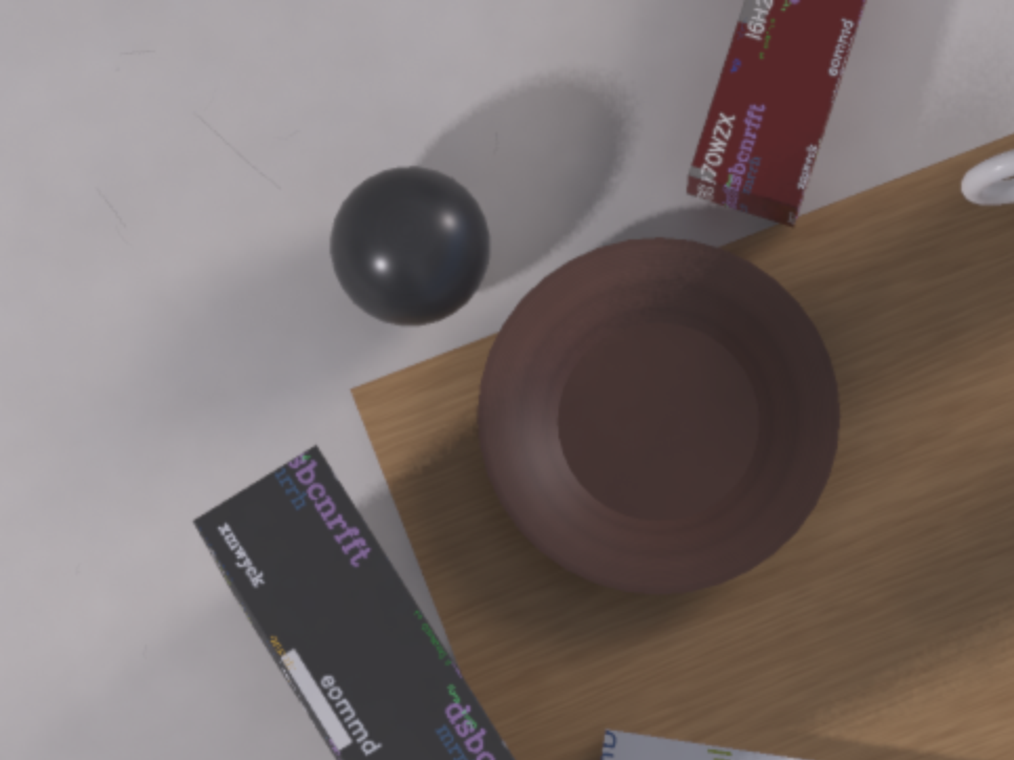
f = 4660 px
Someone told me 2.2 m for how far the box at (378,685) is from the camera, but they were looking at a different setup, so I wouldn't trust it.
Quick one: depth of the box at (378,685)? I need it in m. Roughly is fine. I'd estimate 1.7 m.
